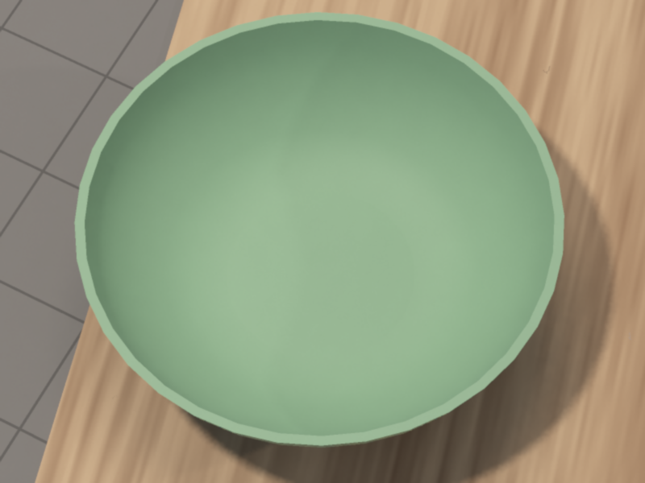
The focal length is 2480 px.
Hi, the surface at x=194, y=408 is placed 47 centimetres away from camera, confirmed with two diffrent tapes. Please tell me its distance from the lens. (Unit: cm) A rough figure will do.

47

